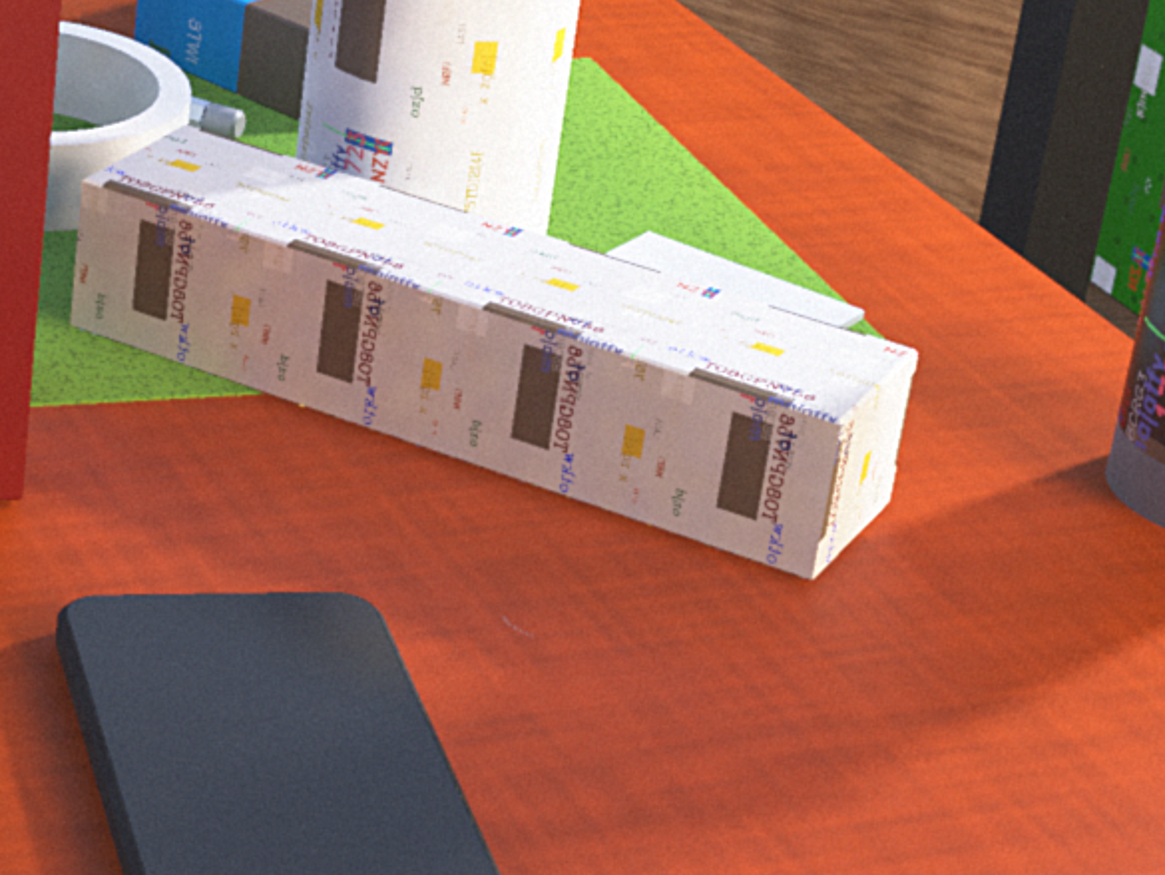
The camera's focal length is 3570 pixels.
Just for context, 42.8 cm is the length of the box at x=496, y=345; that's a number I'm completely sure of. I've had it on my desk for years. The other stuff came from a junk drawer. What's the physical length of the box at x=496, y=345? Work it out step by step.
Physical span = 42.8 cm (your figure)
Answer: 42.8 cm
